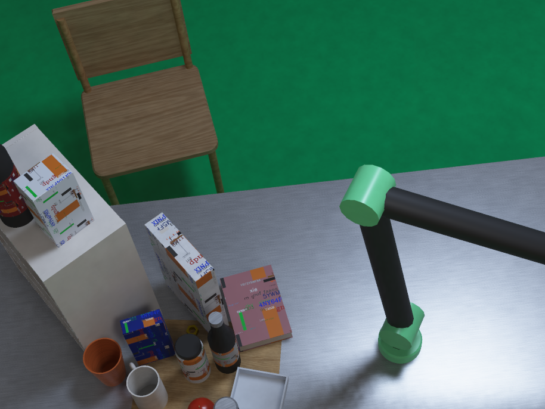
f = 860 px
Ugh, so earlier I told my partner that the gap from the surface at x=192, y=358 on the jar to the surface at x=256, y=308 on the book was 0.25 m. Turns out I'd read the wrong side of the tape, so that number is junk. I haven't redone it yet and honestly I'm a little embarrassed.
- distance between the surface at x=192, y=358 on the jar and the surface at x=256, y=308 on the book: 0.24 m
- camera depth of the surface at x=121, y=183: 3.47 m
